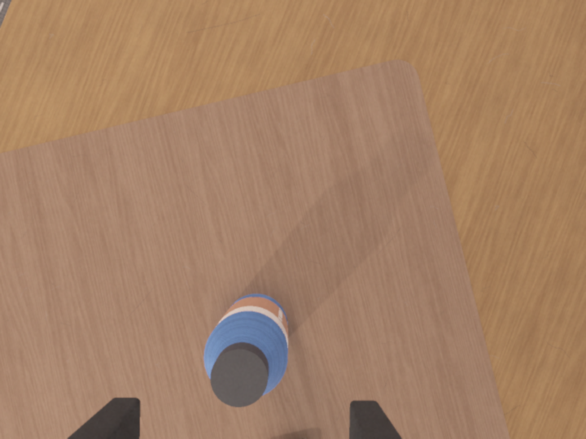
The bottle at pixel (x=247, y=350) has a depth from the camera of 212 millimeters.
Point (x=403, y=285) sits 328 millimeters from the camera.
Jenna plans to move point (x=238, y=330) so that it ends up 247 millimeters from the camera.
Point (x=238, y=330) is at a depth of 236 millimeters.
